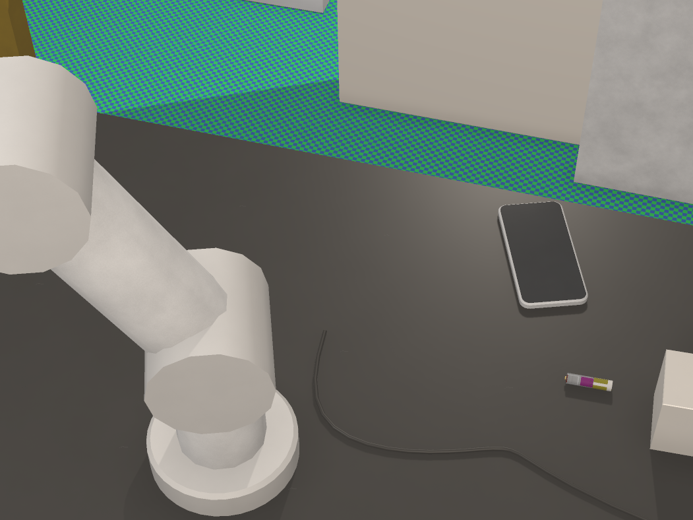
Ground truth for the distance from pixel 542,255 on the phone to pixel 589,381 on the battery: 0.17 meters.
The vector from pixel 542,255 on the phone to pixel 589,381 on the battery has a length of 0.17 meters.
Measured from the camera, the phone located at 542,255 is 1.34 meters away.
